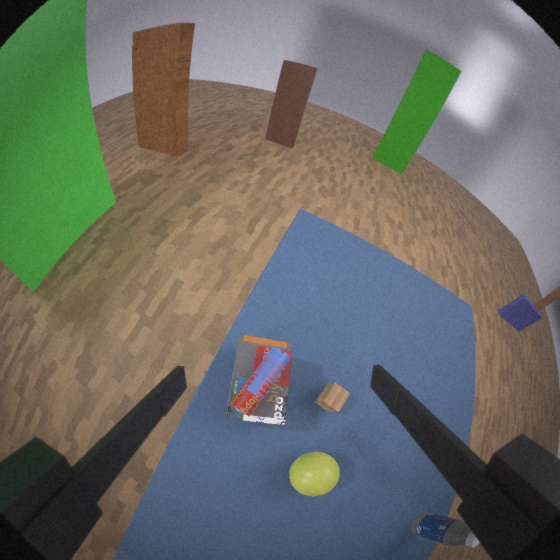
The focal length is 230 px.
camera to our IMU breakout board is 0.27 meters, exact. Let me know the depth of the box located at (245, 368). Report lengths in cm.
~21.1 cm
